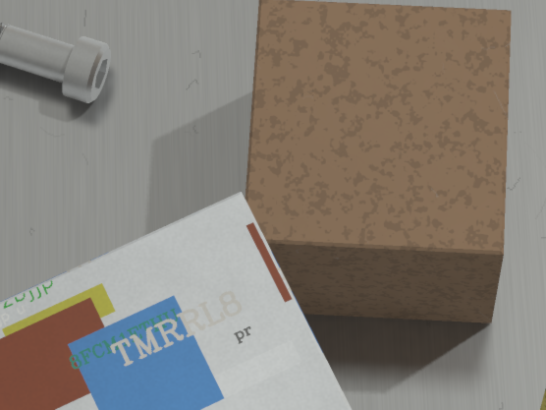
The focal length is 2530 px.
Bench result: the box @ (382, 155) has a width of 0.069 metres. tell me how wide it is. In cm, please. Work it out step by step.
Actual span = 6.9 cm (your figure)
No estimate is needed, so the answer is 6.9 cm.
